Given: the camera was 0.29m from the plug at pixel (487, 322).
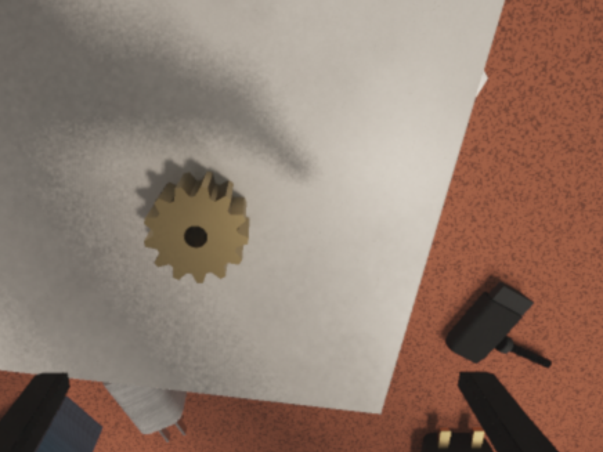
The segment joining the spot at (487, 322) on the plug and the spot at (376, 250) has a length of 0.121m.
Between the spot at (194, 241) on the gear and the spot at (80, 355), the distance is 0.094m.
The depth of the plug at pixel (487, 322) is 0.29m.
